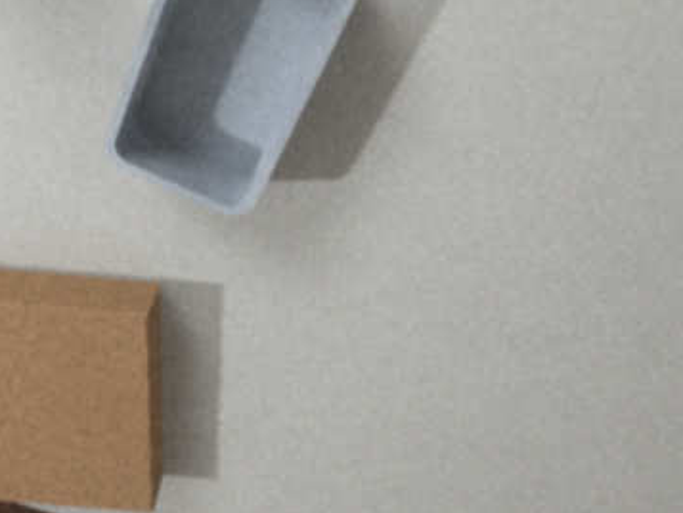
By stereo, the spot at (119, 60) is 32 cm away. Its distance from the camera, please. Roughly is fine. That's 32 cm.
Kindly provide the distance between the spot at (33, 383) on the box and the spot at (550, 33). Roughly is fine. 30 cm
